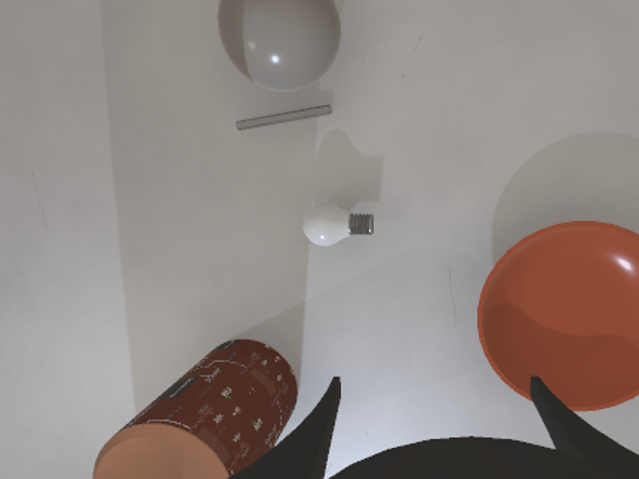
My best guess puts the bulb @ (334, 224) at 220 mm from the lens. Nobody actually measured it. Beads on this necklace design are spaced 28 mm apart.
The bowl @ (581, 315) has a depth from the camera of 258 mm.
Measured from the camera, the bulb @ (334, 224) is 268 mm away.
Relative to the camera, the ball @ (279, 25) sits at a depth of 216 mm.
